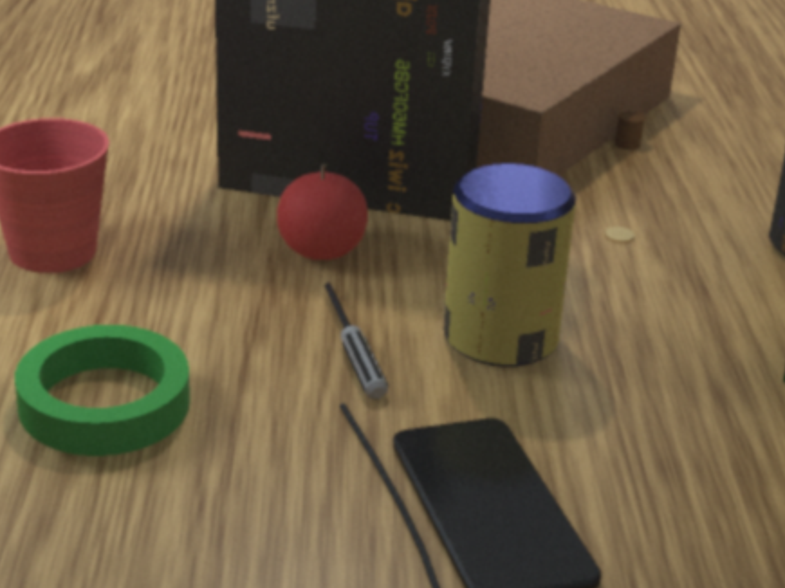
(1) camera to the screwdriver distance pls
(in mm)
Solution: 907 mm
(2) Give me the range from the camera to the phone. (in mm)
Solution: 781 mm
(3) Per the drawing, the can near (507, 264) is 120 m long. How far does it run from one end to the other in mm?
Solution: It looks closer to 125 mm, so I'd double-check that 120 m.
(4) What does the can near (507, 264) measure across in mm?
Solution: 72 mm
